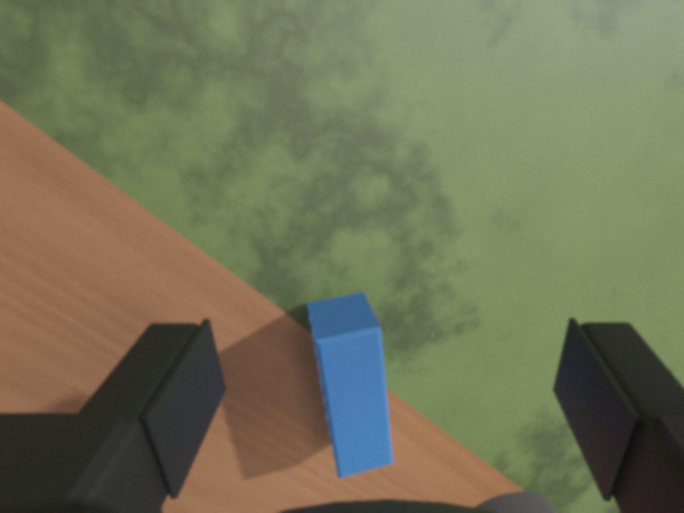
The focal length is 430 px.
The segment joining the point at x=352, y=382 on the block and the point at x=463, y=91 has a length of 12.9 cm.
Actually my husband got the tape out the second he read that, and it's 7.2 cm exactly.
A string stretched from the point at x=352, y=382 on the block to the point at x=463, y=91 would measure 7.2 cm.
